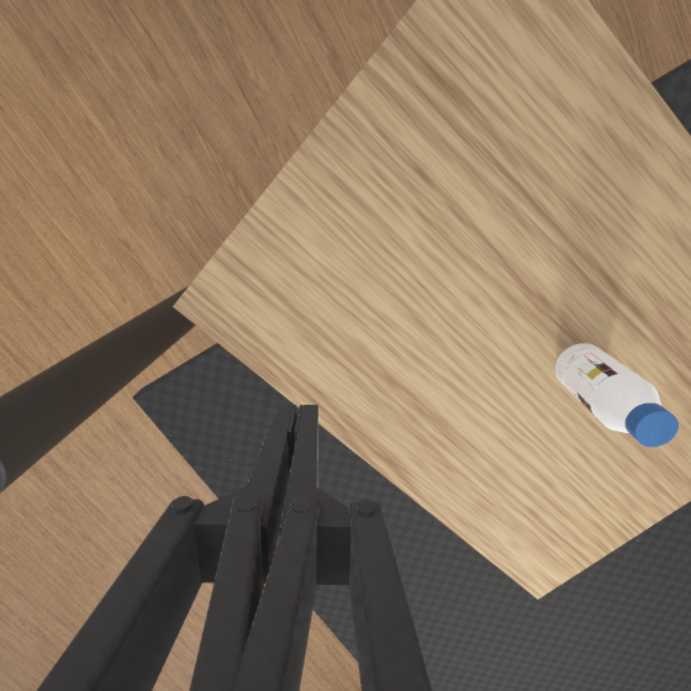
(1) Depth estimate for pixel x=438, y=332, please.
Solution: about 411 mm
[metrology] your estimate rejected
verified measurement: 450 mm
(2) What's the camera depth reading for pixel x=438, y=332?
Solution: 450 mm
